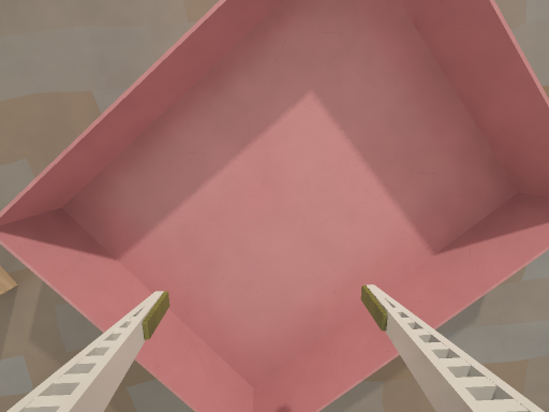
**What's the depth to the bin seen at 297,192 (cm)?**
21.7 cm

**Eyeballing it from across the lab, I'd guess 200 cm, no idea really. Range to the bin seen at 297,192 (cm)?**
21.7 cm

